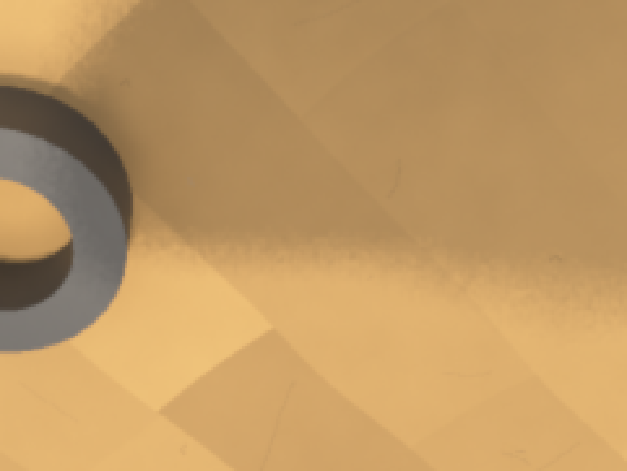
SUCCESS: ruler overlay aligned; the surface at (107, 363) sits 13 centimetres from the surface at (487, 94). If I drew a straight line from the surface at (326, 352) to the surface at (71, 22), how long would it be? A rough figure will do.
12 centimetres
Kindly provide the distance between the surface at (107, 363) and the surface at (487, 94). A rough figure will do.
13 centimetres
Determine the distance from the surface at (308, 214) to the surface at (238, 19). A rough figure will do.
6 centimetres
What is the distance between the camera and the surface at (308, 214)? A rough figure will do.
29 centimetres
